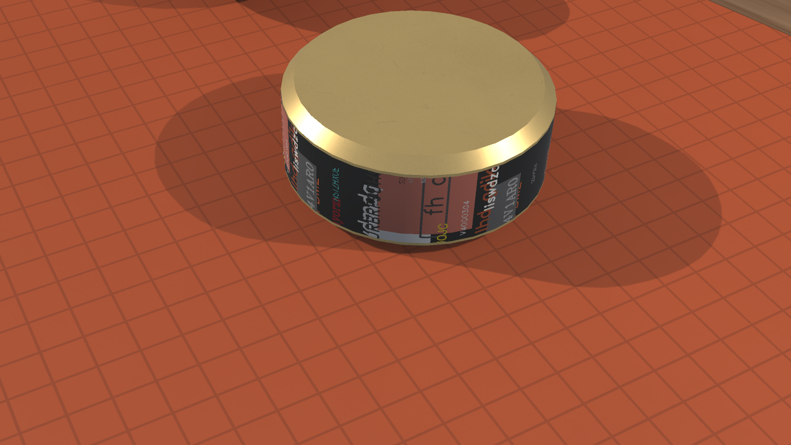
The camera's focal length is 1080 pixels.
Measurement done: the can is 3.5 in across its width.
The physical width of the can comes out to 3.5 in.
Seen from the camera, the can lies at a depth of 13.5 in.
